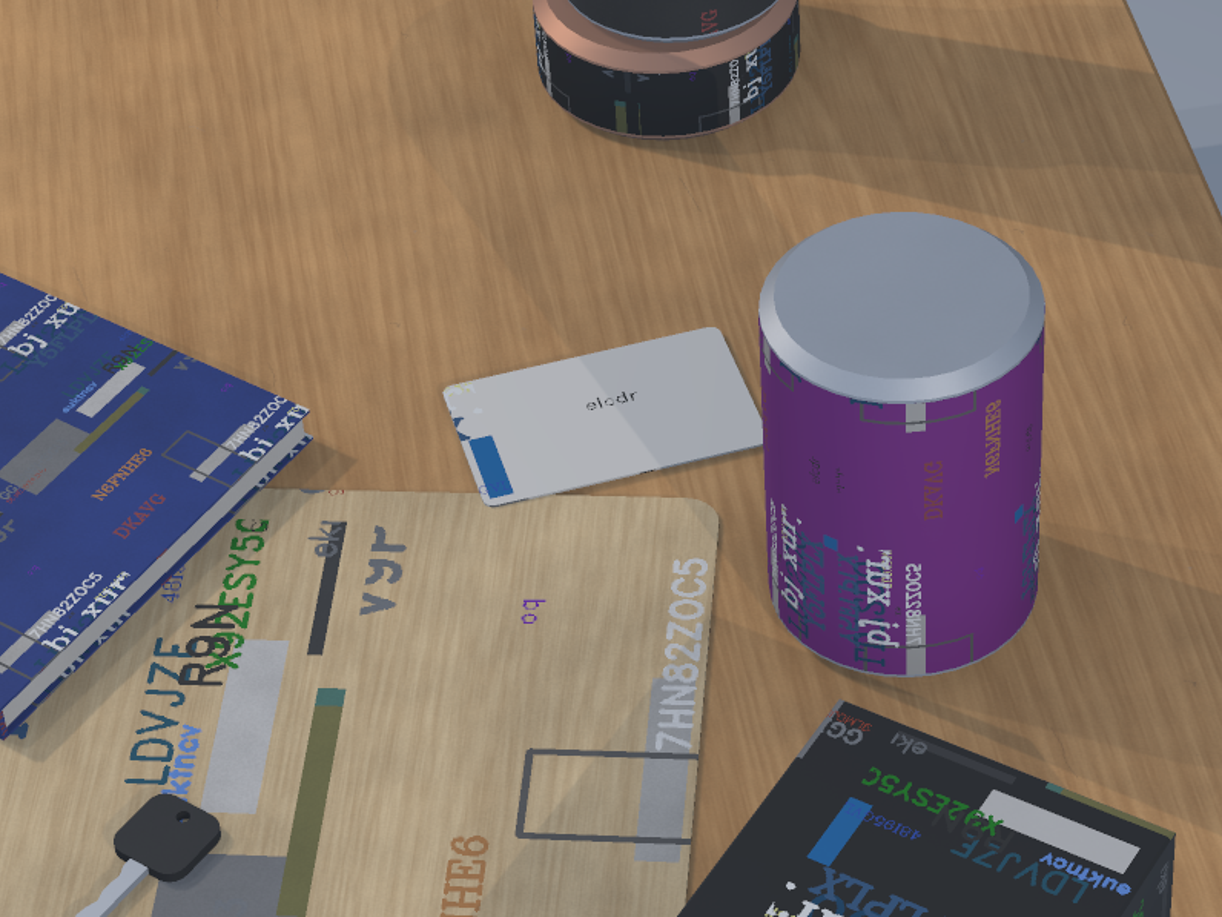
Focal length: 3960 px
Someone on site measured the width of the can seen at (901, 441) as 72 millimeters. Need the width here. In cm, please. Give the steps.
Real size = 7.2 cm (from the question)
No estimate is needed, so the answer is 7.2 cm.
